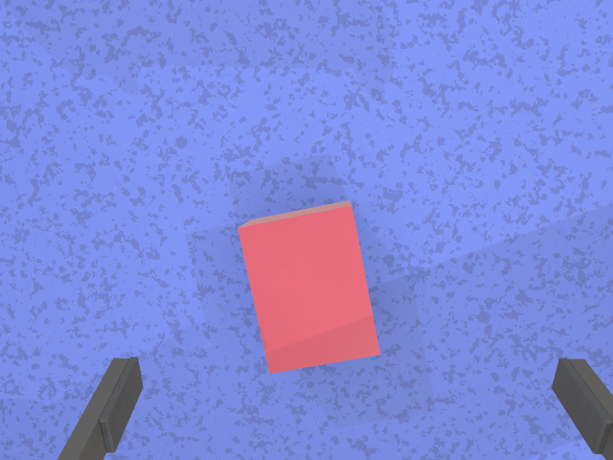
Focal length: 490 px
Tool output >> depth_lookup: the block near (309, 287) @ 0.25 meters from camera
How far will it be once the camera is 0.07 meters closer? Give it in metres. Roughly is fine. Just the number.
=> 0.18
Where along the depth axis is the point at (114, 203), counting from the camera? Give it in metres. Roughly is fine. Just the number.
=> 0.29
